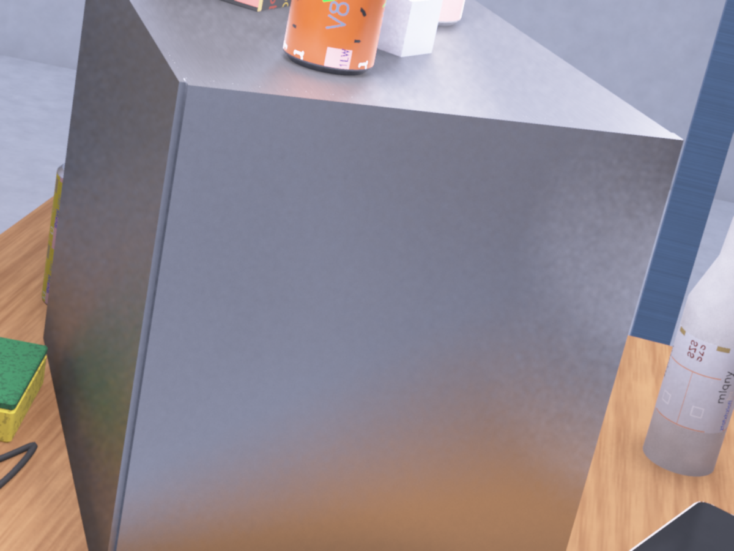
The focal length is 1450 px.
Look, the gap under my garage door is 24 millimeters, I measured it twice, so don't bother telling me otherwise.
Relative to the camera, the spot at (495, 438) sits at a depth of 885 millimeters.
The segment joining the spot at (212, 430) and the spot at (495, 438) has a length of 178 millimeters.
